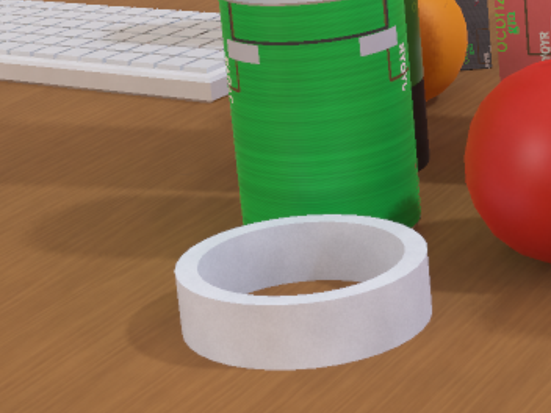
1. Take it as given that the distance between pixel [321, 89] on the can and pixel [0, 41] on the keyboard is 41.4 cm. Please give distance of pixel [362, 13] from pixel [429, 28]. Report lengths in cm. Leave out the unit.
19.1
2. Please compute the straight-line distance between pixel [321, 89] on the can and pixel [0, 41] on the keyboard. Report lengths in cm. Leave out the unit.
41.4
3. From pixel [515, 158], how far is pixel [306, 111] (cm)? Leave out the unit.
8.6
